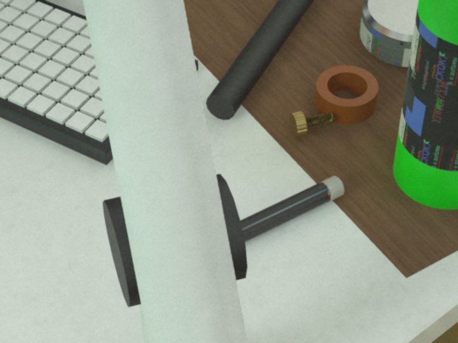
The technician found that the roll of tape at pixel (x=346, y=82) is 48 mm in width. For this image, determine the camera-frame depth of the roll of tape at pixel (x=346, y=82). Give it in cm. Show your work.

Real size = 4.8 cm (from the question)
Edges: (316, 92), (377, 96)
Size in the image = sqrt((377 - 316)^2 + (96 - 92)^2) = 61 px
Focal length ≈ 1050 px
Depth = focal length * real size / size in the image = 1050 * 4.8 / 61 = 82.6 cm
